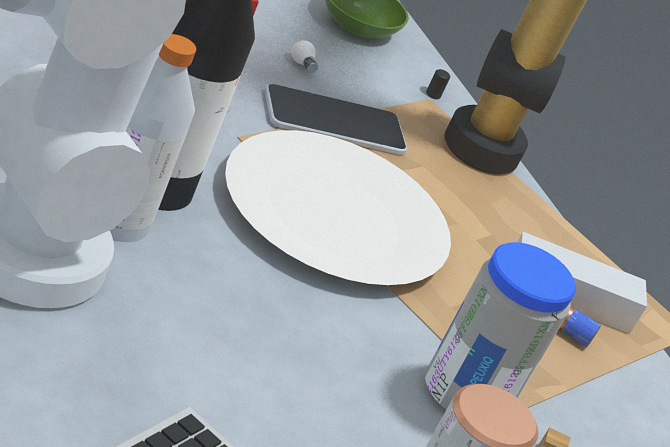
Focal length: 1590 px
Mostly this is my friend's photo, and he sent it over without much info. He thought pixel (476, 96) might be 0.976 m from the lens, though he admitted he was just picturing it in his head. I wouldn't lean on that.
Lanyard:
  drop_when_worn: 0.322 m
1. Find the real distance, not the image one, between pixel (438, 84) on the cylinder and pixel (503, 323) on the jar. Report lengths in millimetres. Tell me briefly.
Straight line: 564 mm.
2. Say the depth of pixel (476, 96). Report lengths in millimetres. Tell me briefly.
3366 mm or so.
